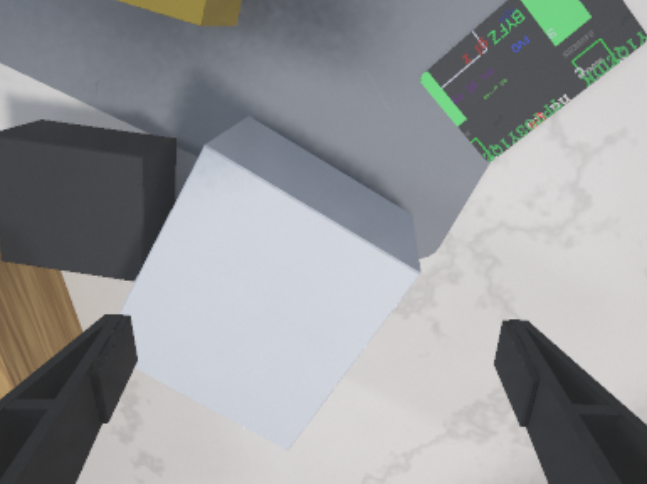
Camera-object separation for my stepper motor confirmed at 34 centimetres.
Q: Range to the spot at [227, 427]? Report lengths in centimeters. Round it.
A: 34 centimetres
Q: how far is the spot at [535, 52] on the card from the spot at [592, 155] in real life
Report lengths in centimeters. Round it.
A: 6 centimetres
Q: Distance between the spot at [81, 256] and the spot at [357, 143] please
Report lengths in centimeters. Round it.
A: 14 centimetres
